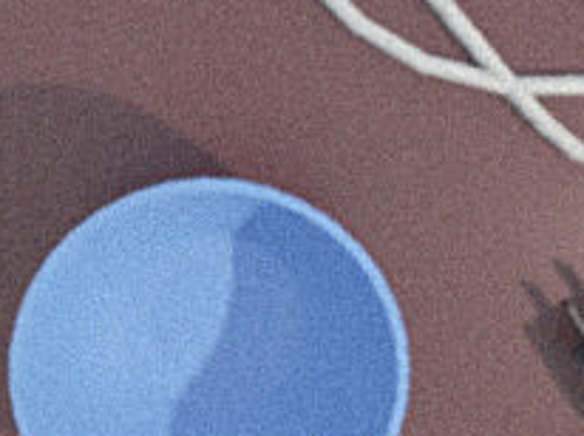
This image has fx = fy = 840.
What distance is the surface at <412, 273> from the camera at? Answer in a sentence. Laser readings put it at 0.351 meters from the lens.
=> The camera is separated from the surface at <412, 273> by 0.351 meters.
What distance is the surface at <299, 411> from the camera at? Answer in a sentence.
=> The distance from the camera to the surface at <299, 411> is 0.344 meters.
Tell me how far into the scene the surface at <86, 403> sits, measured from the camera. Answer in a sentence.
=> The depth at the surface at <86, 403> is 0.327 meters.
